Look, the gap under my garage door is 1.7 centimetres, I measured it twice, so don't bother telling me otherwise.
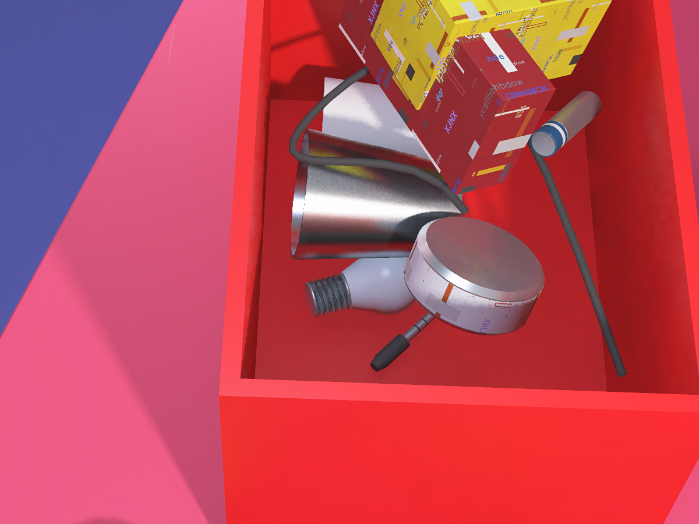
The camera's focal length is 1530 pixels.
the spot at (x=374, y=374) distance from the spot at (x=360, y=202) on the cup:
13 centimetres.
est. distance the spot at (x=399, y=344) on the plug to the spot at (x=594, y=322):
14.1 centimetres.
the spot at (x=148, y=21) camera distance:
219 centimetres.
